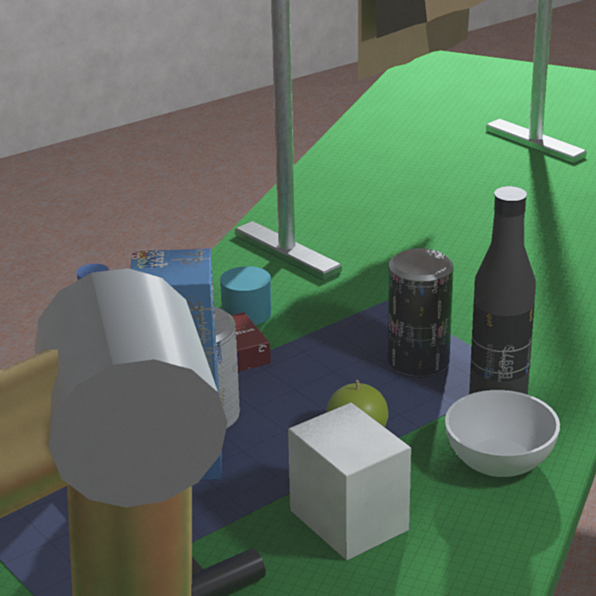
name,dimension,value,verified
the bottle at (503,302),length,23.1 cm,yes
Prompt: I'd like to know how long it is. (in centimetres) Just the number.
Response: 23.1

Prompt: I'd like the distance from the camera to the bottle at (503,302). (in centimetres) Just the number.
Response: 150.1

